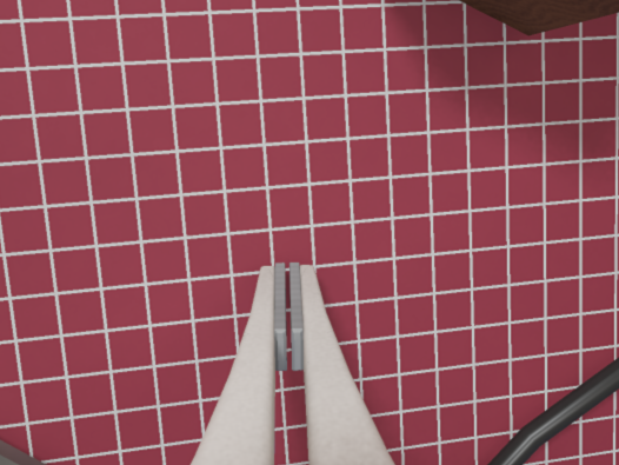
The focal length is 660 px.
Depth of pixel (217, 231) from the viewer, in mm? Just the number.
128
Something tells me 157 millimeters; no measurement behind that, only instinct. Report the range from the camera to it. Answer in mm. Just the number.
128
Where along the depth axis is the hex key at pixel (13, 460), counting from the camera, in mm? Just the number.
123
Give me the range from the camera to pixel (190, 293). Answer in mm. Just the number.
129
